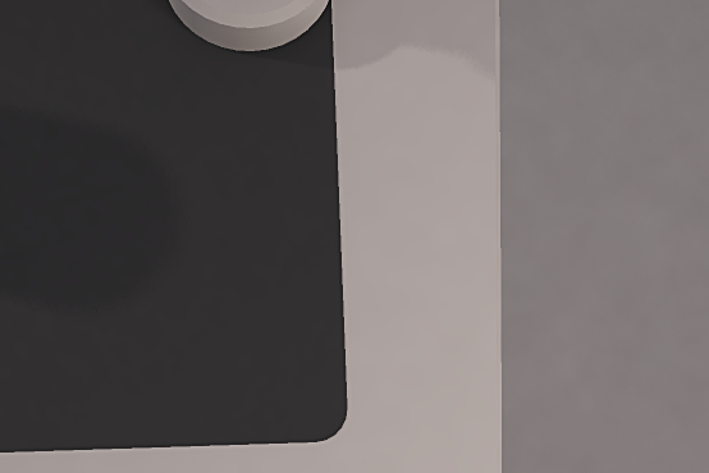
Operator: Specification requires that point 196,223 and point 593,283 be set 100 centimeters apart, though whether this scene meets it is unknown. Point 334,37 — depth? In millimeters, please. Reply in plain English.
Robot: Roughly 741 millimetres.
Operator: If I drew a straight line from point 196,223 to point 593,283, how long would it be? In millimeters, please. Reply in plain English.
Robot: Just about 748 millimetres.
